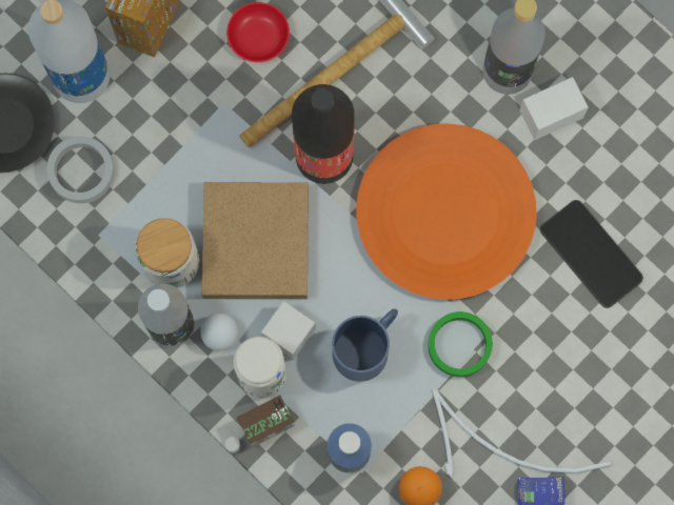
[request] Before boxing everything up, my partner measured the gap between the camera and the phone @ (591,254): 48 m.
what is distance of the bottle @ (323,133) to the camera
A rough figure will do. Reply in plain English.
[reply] Looks like 2.7 m.
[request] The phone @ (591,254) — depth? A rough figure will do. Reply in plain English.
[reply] Roughly 2.9 m. The 48 m figure must have the wrong number or unit.
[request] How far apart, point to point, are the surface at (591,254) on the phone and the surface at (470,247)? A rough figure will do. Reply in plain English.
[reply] That's roughly 0.2 m.
